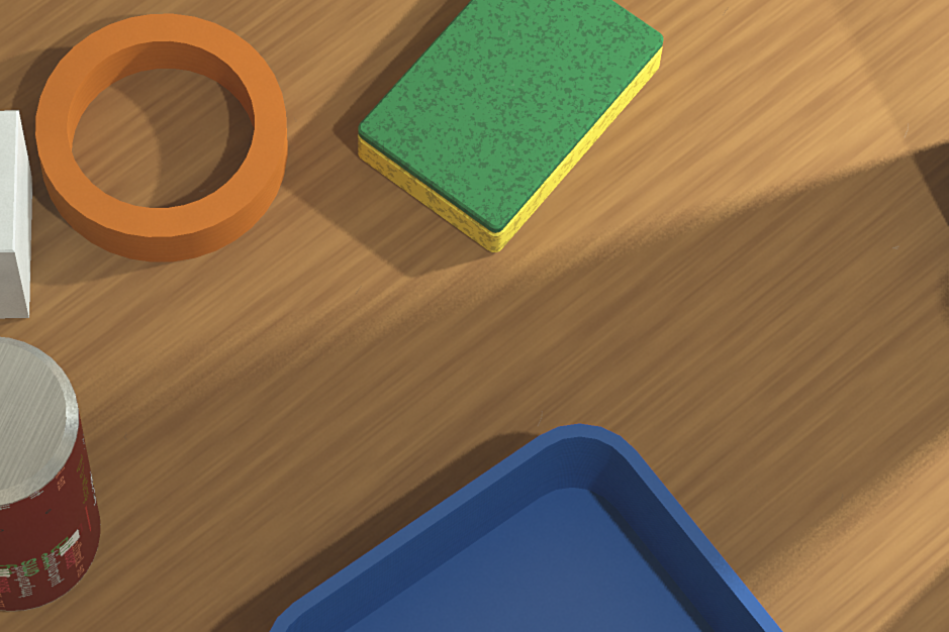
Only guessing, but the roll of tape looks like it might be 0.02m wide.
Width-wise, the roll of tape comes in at 0.1m.
